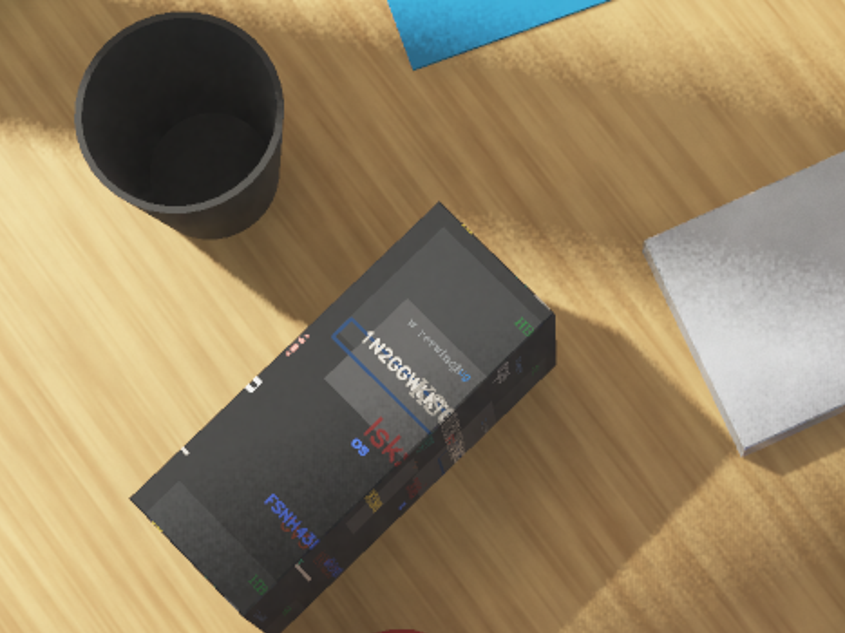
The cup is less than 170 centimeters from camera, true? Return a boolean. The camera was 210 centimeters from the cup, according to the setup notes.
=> False.
